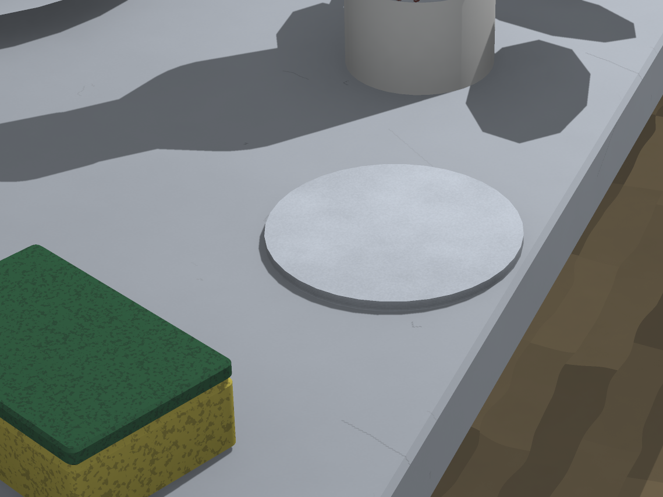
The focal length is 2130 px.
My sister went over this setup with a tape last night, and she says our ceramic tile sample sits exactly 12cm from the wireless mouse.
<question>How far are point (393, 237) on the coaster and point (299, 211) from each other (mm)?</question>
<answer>Roughly 38 millimeters.</answer>
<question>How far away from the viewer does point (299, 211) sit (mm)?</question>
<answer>That's 755 millimeters.</answer>
